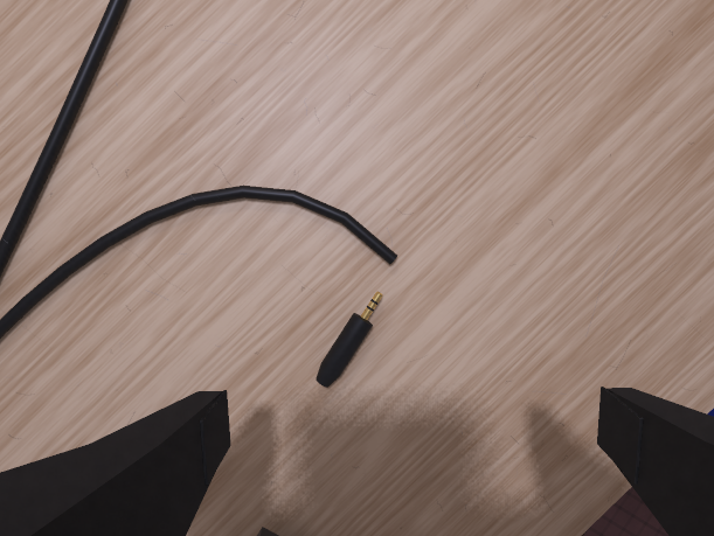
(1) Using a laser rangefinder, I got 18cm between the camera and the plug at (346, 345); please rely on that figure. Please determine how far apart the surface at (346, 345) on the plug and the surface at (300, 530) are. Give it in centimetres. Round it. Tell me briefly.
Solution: I get 9cm.
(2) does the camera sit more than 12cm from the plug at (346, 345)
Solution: Yes
